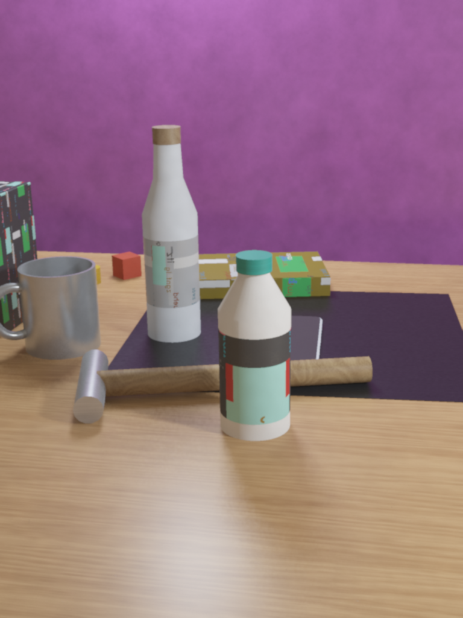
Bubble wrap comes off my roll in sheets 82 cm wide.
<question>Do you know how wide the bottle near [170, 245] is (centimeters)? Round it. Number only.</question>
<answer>6</answer>
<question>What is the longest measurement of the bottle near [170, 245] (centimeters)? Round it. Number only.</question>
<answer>23</answer>
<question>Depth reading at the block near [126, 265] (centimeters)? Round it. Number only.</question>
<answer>114</answer>
